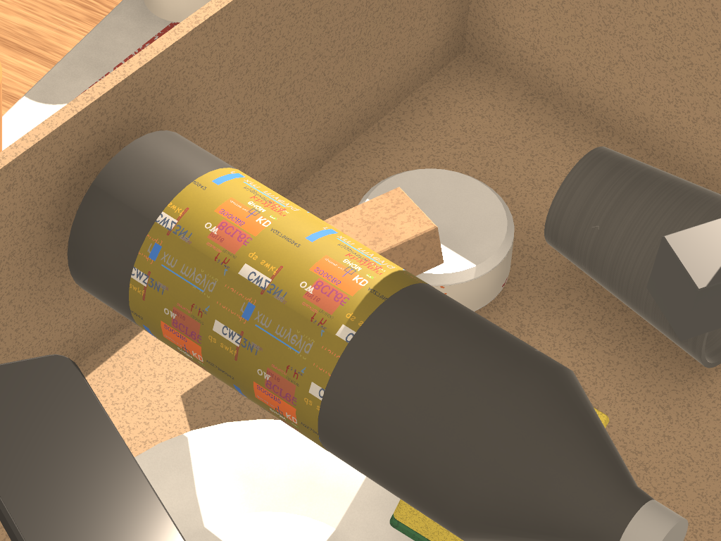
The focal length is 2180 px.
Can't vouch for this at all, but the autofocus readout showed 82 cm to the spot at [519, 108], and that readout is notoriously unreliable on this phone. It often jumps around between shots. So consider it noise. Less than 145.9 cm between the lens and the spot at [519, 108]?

Yes

